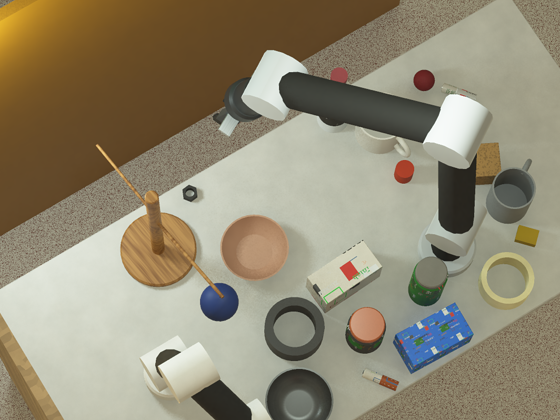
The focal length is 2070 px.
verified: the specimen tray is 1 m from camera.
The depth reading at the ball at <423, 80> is 3.81 m.
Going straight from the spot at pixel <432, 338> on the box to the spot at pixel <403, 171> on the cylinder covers 0.32 m.
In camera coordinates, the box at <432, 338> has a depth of 3.65 m.
